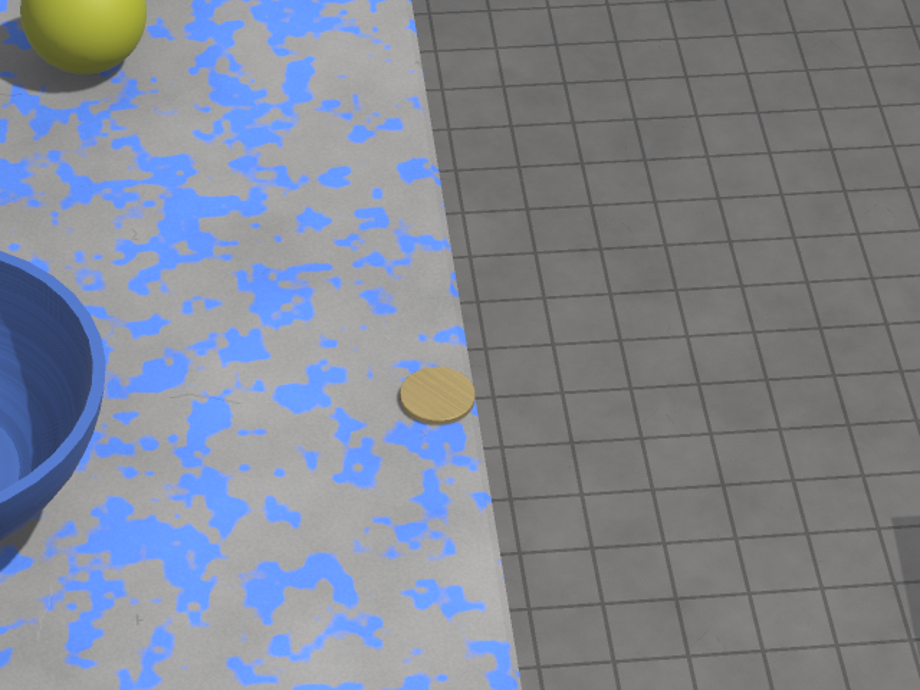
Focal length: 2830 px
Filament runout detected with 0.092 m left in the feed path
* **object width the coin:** 0.019 m
